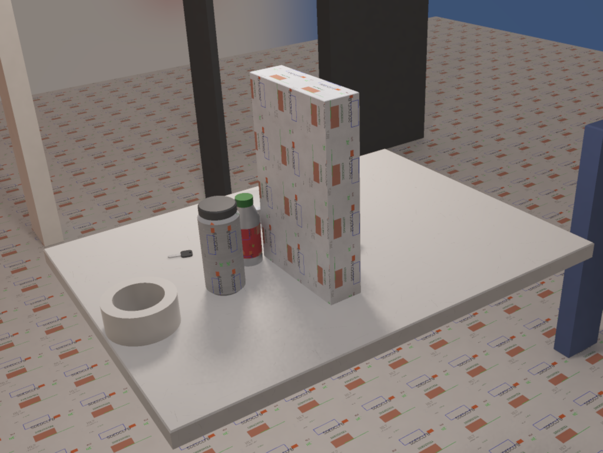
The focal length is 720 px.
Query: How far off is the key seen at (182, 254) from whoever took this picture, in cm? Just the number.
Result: 124.8
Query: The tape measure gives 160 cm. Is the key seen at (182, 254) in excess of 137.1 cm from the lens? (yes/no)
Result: Yes
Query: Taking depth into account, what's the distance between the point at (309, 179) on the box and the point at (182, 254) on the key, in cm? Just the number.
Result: 41.6
